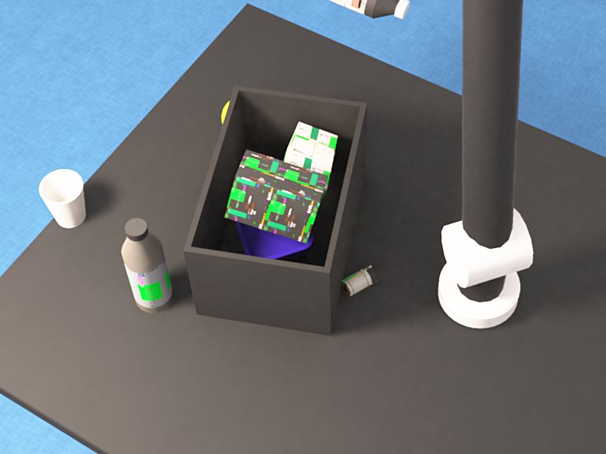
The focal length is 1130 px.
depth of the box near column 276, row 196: 1.54 m
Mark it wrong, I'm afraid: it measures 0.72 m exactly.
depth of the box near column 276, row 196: 0.72 m
